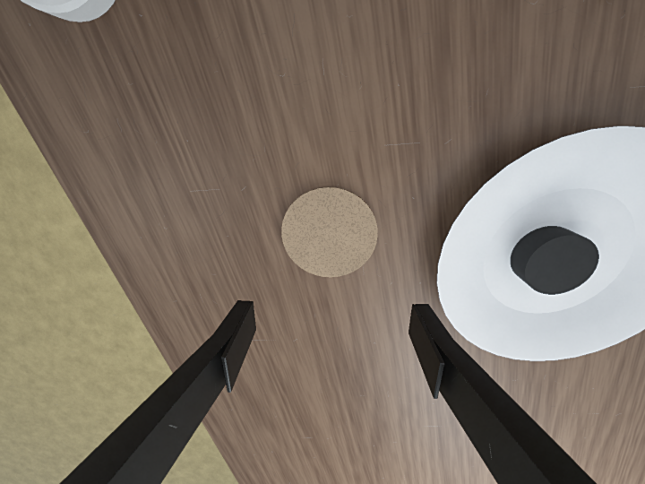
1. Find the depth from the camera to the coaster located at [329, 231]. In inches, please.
9.8 in
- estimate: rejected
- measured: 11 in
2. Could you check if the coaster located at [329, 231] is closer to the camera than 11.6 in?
Yes
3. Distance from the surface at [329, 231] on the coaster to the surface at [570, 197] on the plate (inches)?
8.9 in
